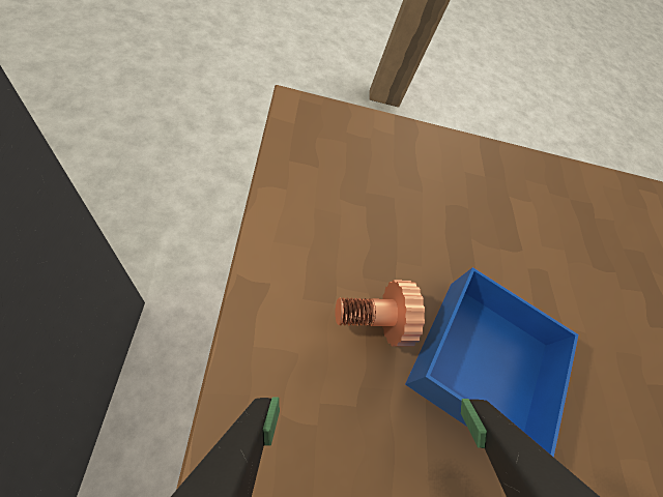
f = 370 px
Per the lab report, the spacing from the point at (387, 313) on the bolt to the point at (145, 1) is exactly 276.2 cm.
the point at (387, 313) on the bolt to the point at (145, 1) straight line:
276.2 cm
